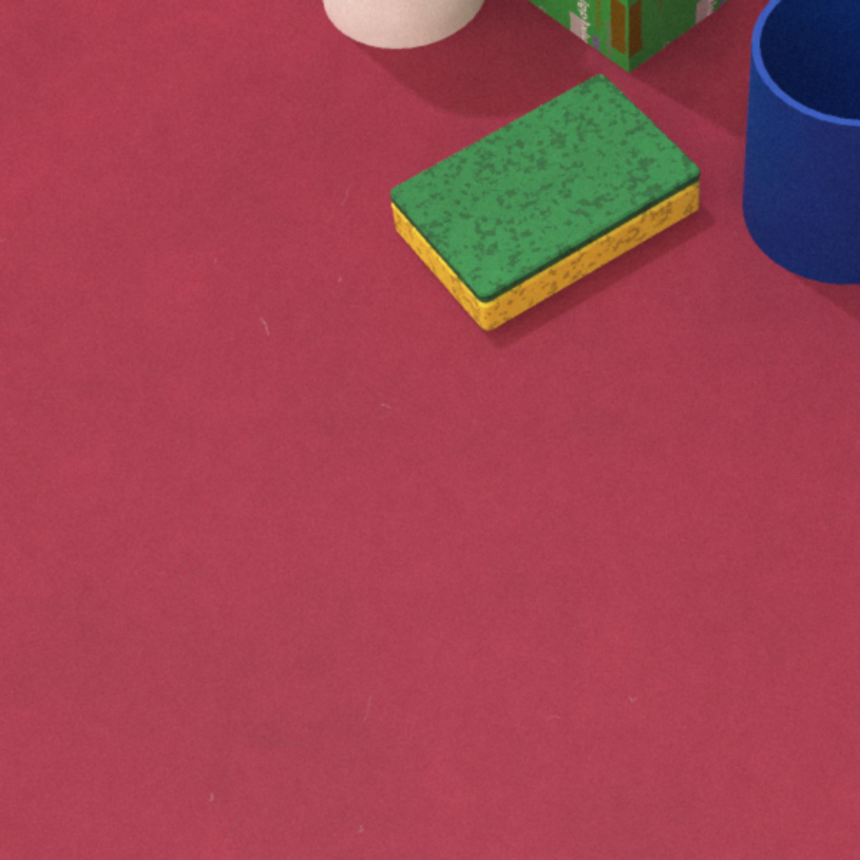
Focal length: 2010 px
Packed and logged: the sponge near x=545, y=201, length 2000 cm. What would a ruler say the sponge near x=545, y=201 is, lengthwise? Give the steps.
2000 cm can't be right, so I'll go by the picture.
Distance ~ 81.9 cm
Edge pixels: (429, 266), (661, 131)
Size in the image = sqrt((661 - 429)**2 + (266 - 131)**2) = 268 px
Physical size = distance * size in the image / focal length = 81.9 * 268 / 2010 = 10.9 cm
